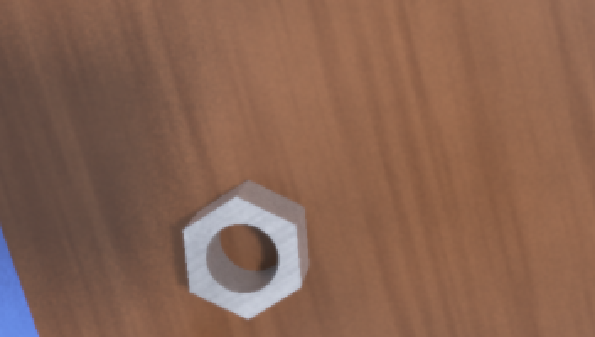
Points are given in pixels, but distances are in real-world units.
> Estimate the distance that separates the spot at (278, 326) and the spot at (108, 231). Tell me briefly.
approx 3.5 cm
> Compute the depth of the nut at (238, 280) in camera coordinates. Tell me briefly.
It's roughly 17.2 cm from the lens.
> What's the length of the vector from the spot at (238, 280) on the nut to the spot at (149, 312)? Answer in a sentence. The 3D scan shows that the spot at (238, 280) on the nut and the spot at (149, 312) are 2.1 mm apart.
About 2.1 cm, going by the photo. Is 2.1 mm a typo?
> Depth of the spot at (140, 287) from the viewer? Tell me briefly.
Looks like 18.1 cm.
